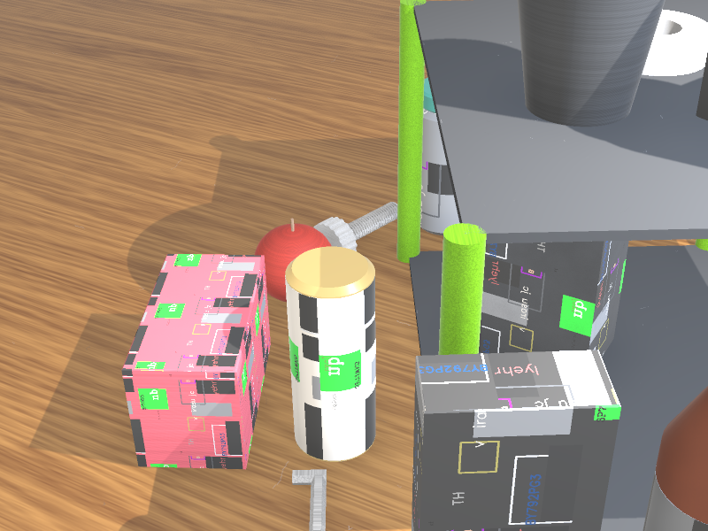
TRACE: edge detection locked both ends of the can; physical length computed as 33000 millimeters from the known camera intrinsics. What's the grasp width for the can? ~51 millimeters
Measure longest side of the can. I think there's been a mix-up: it looks like 138 millimeters, not 33000 millimeters.
